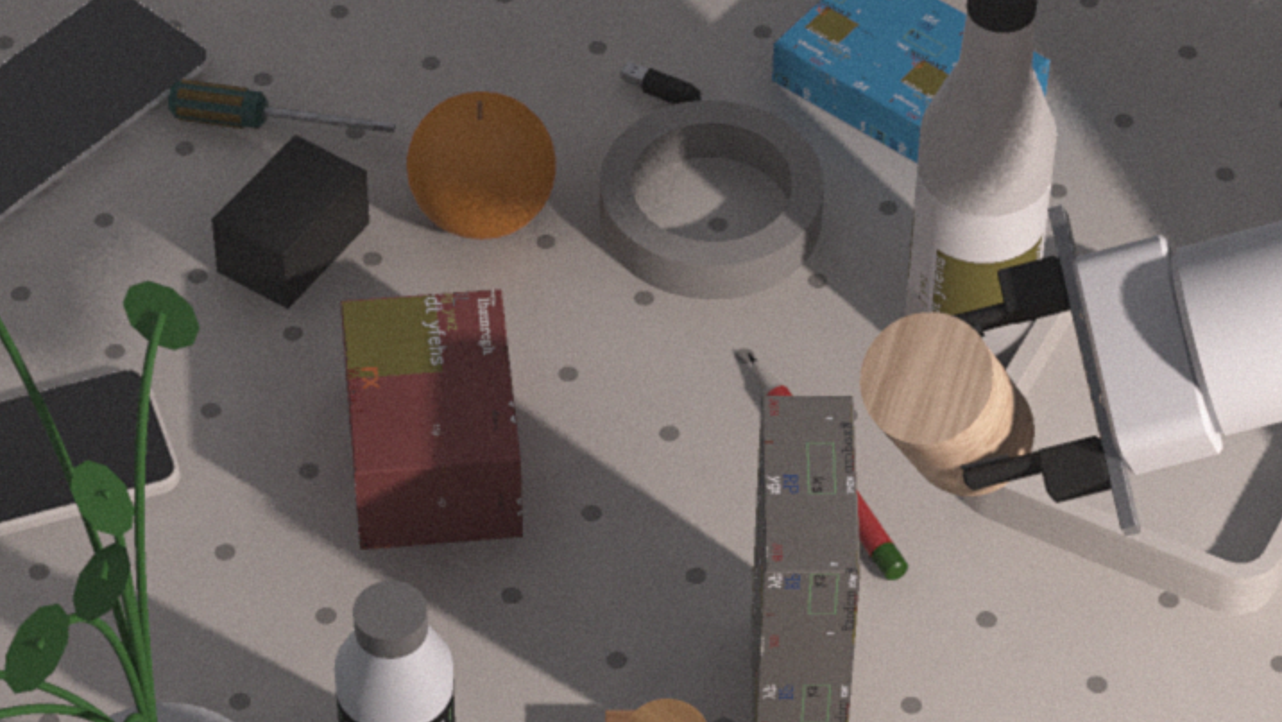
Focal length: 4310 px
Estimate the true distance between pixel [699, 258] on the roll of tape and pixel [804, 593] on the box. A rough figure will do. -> It comes to 0.3 metres.
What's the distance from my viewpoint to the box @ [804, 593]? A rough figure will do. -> Maybe 1.7 metres.
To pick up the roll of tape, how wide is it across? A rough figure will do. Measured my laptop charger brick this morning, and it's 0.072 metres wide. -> Something like 0.1 metres.
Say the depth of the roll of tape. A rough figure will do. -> 2 metres from the camera.
